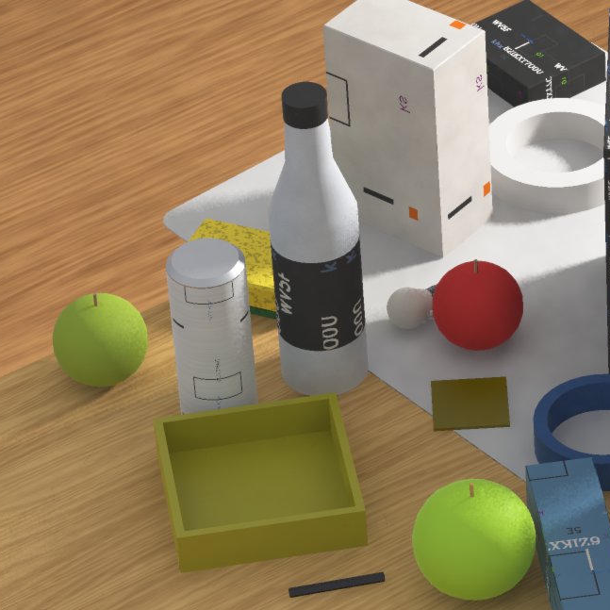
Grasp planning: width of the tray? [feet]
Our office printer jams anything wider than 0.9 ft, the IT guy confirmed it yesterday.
Around 0.4 ft across.
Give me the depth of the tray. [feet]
About 9.4 ft from the camera.
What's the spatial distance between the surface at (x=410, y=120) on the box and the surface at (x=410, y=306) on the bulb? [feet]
Around 0.4 ft, point to point.
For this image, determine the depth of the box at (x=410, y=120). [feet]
Looks like 9.8 ft.
